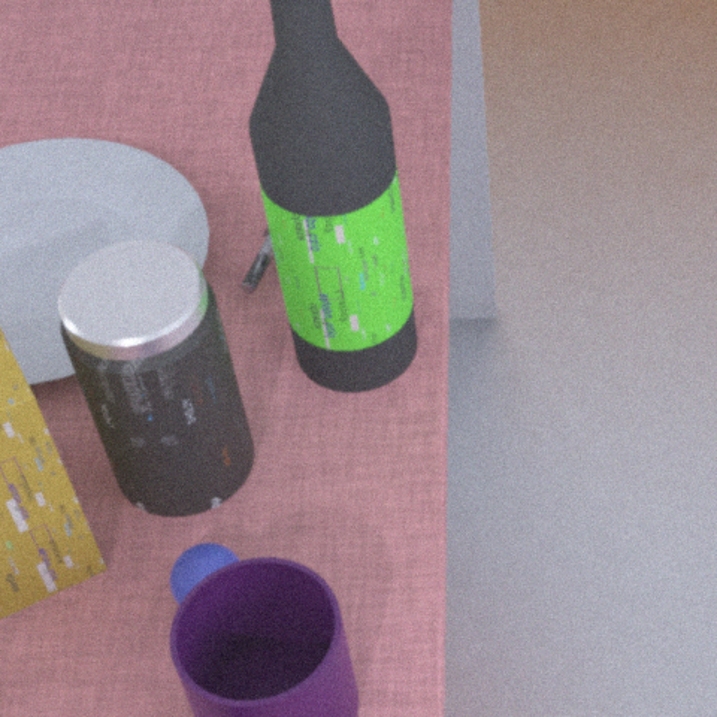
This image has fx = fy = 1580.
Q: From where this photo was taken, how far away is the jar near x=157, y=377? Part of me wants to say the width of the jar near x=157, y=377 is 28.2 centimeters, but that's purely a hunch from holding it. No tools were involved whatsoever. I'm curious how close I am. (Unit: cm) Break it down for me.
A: Real span ≈ 7.7 cm
Edge pixels: (86, 402), (228, 354)
Span in the image = sqrt((228 - 86)^2 + (402 - 354)^2) = 150 px
Distance = focal length * real span / span in the image = 1580 * 7.7 / 150 = 81.1 cm
